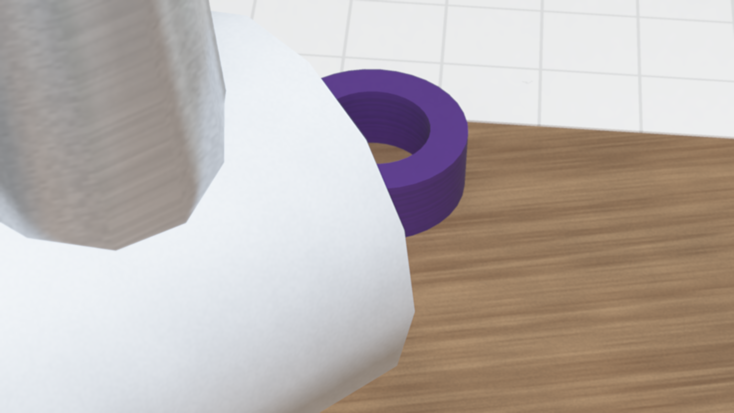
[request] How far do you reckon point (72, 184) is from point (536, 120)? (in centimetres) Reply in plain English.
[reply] My estimate is 31.8 centimetres.
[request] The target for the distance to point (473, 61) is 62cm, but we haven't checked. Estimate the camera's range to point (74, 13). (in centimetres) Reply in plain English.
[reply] About 33.7 centimetres.
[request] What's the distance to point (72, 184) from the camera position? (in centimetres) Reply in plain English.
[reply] 35 centimetres or so.
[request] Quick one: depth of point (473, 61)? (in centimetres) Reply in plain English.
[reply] That's 67.3 centimetres.
